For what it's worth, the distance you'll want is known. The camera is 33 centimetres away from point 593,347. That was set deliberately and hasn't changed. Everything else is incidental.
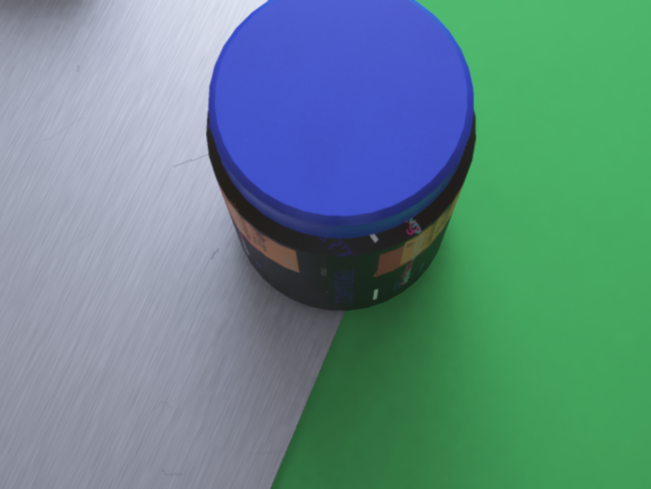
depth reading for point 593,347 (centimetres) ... 33
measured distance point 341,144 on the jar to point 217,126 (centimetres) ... 3
